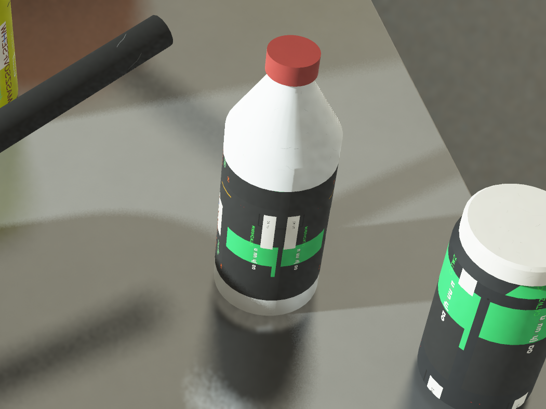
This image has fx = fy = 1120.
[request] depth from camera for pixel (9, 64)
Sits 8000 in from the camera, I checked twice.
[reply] 8000 in can't be right. It looks like about 31.9 in.
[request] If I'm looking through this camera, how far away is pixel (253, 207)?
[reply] 25.8 in
